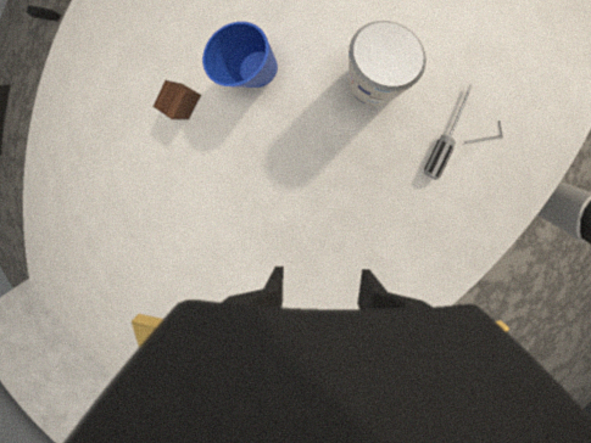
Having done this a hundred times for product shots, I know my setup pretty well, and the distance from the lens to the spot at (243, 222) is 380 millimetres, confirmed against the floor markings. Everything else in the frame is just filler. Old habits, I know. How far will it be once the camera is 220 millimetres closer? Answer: 160 millimetres
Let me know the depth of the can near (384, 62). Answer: 173 millimetres
